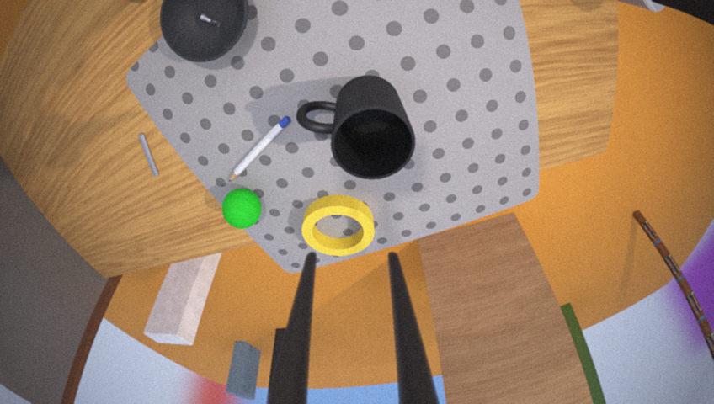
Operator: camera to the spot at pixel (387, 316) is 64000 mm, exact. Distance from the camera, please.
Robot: About 2152 mm, going by the photo. Is 64000 mm a typo?
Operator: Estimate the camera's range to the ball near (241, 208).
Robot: 346 mm.
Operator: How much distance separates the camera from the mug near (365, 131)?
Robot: 329 mm.
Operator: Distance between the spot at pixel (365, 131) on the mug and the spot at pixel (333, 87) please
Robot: 65 mm.
